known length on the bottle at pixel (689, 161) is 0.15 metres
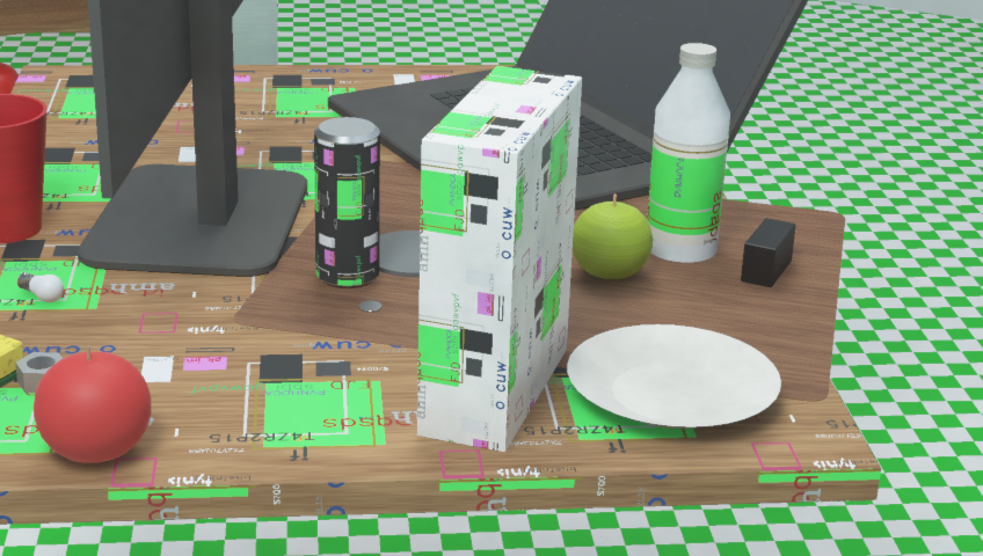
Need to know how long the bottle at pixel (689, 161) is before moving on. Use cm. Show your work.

True size = 15.0 cm (given)
There's nothing to calculate: the length is 15.0 cm.
